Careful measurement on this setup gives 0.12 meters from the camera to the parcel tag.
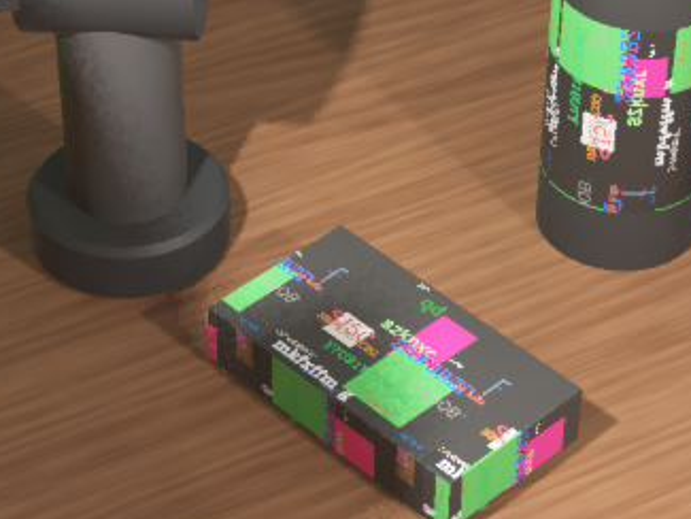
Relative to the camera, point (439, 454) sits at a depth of 1.21 meters.
